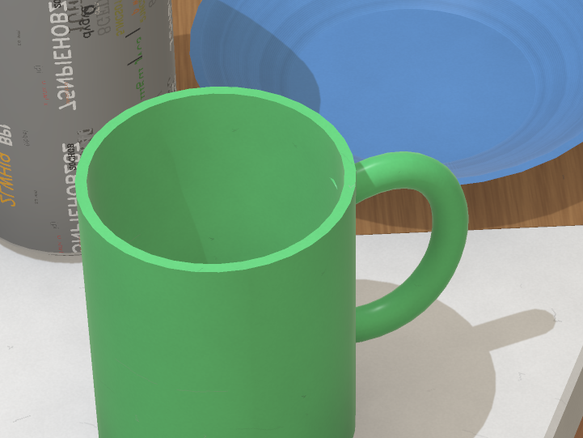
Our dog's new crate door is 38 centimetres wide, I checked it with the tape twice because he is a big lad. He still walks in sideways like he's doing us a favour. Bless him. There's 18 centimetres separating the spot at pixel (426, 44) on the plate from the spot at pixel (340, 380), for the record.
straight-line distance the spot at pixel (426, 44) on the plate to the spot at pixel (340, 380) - 18 centimetres.
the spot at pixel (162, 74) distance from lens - 75.3 centimetres.
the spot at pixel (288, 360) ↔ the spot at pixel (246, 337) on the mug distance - 1.7 centimetres.
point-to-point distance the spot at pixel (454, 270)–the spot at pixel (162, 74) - 10.2 centimetres.
